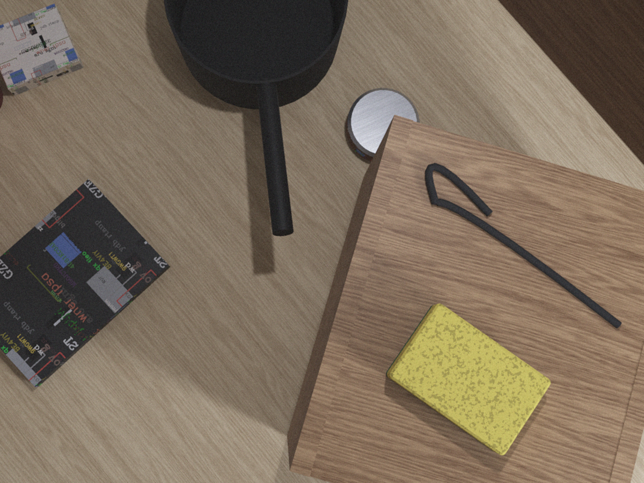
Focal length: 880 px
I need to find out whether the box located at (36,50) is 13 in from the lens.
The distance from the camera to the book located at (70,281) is 39.6 in.
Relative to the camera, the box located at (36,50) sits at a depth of 40.4 in.
